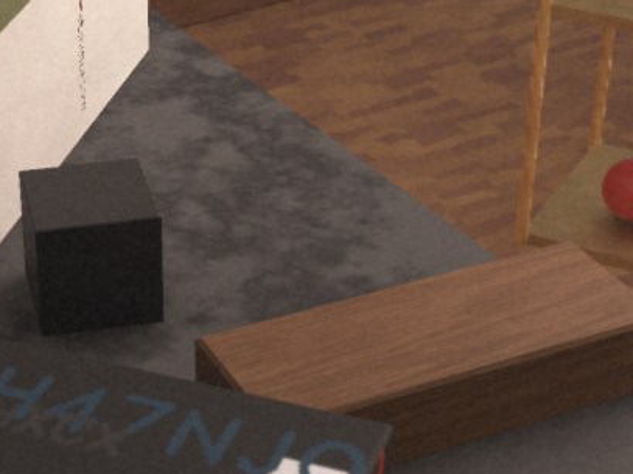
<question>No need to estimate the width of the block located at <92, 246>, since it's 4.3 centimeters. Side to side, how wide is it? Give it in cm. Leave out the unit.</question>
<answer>4.3</answer>
